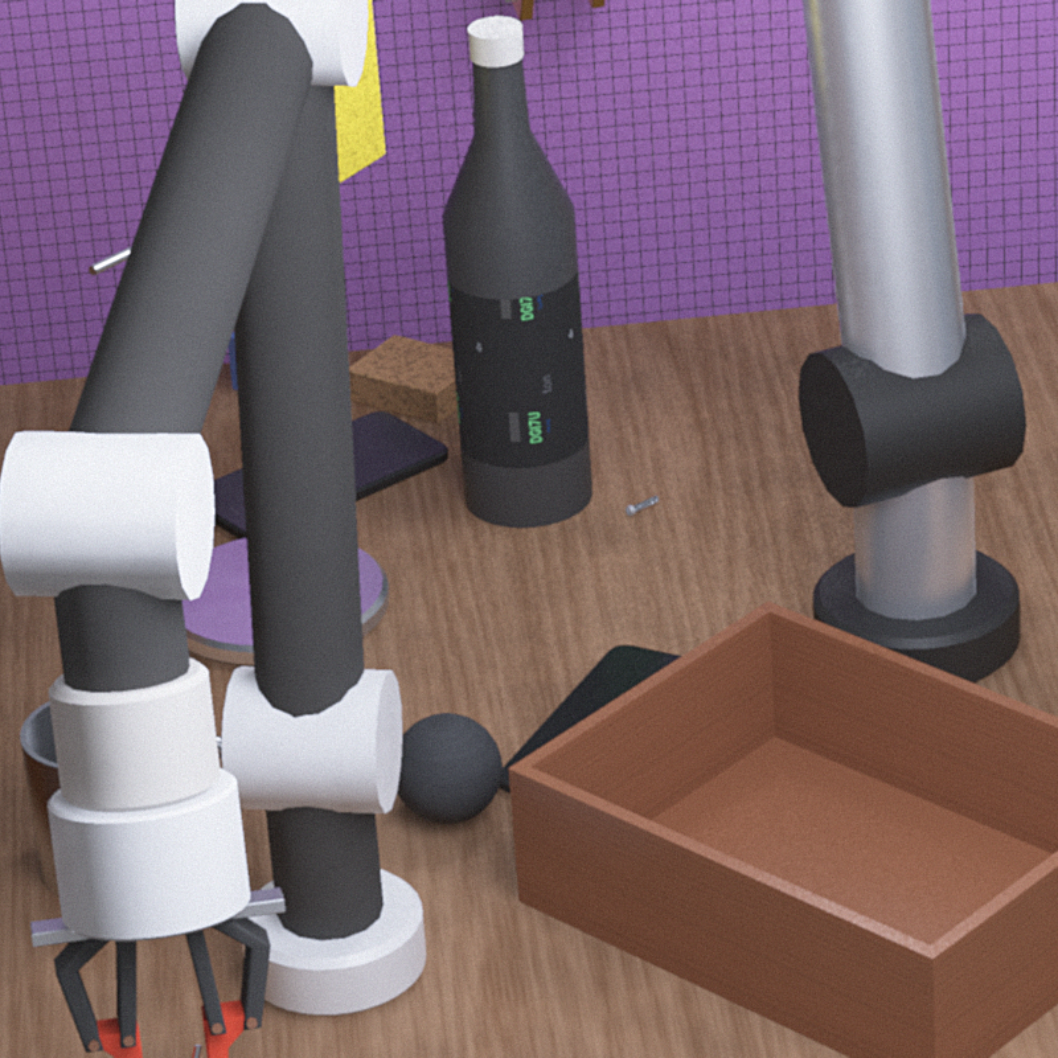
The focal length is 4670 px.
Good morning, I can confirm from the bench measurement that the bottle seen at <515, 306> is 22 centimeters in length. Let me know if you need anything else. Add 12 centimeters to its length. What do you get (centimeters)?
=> Going by the figure you gave, it's 34 centimeters.
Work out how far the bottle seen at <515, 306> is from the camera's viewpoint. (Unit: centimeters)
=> The z-distance from the camera to the bottle seen at <515, 306> is 190 centimeters.
